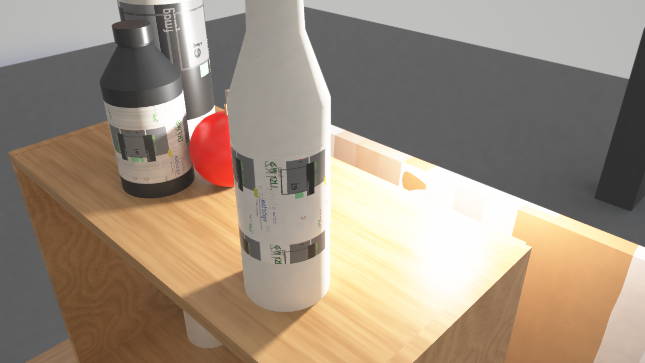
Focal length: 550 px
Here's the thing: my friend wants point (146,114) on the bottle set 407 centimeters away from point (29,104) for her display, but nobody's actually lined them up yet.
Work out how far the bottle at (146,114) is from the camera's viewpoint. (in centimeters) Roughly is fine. The camera sees the bottle at (146,114) at a depth of 44 centimeters.
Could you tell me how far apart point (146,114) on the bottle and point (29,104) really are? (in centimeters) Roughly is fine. The straight-line distance between point (146,114) on the bottle and point (29,104) is 381 centimeters.
